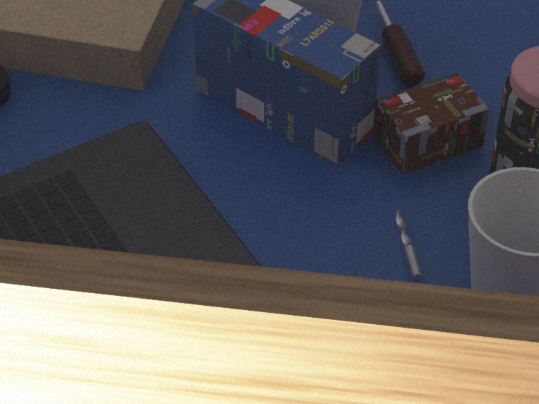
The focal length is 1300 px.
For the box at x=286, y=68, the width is 11.8cm.
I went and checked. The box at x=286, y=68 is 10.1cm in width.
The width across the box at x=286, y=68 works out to 10.1cm.
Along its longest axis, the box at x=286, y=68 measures 15.5cm.
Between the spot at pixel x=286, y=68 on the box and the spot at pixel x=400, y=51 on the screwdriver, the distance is 13.8cm.
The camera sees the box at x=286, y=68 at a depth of 96.5cm.
